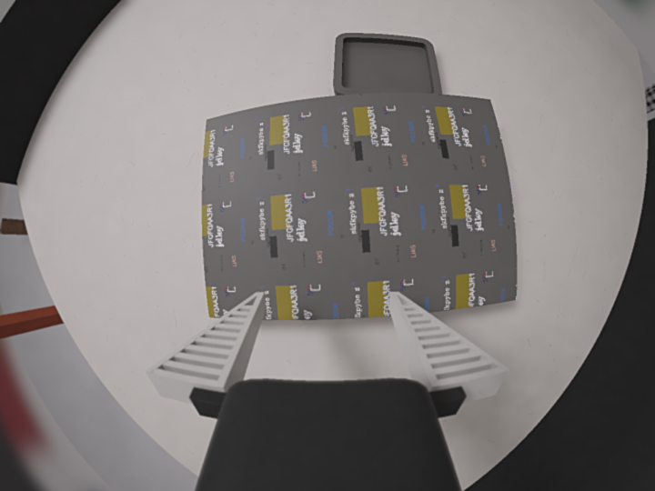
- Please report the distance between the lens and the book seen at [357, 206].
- 162 mm
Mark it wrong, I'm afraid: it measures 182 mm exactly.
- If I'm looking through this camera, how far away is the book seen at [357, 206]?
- 182 mm
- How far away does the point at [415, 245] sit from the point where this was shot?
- 178 mm
